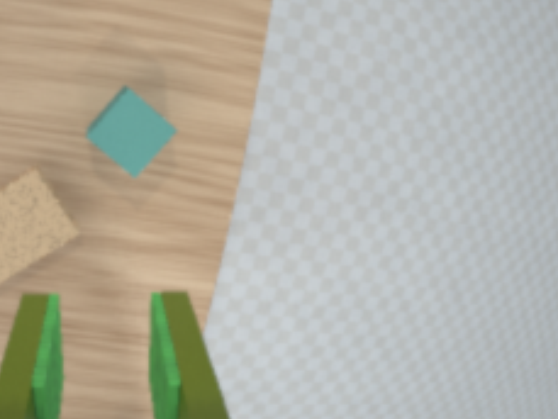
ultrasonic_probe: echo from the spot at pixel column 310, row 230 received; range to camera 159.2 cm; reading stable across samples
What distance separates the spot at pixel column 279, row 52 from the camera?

around 140.7 cm

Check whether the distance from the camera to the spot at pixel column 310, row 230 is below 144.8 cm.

no

